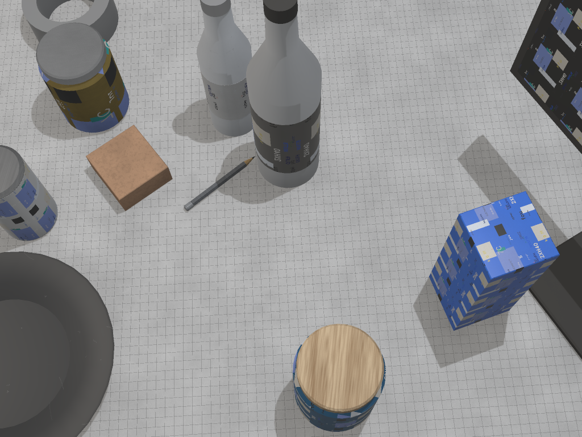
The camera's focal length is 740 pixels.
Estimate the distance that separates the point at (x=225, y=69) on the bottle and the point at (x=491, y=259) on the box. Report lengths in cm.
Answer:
34.6 cm.
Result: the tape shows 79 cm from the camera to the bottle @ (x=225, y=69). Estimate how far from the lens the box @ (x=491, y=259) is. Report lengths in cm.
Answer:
65.8 cm.
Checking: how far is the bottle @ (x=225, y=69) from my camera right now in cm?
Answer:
79 cm.
